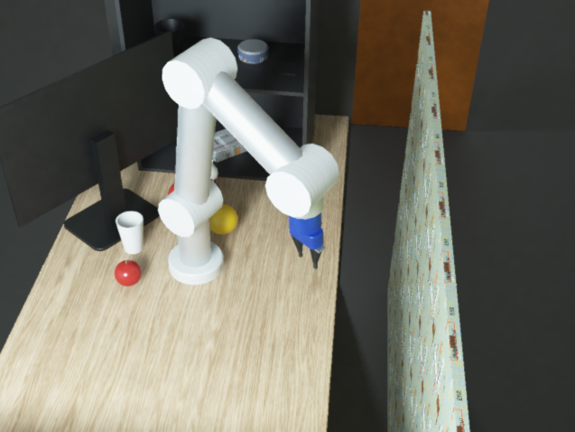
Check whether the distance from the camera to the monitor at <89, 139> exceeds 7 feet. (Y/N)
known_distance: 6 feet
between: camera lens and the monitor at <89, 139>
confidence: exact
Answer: N
